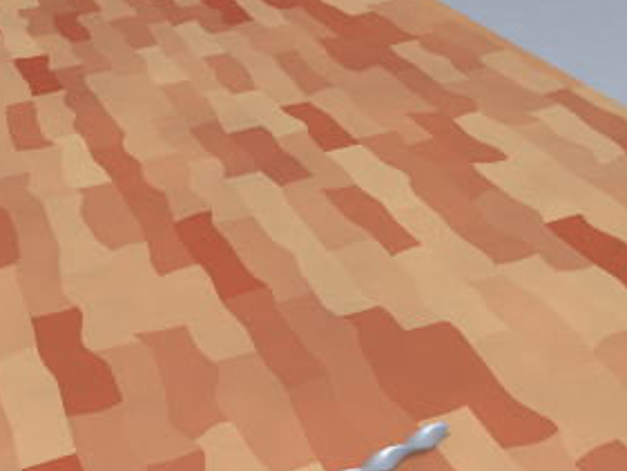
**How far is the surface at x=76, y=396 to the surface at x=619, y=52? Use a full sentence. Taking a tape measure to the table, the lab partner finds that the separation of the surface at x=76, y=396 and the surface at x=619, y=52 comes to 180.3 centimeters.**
As the crow flies, the surface at x=76, y=396 to the surface at x=619, y=52 is 180.3 centimeters.

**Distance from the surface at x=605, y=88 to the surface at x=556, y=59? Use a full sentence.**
A string stretched from the surface at x=556, y=59 to the surface at x=605, y=88 would measure 15.1 centimeters.

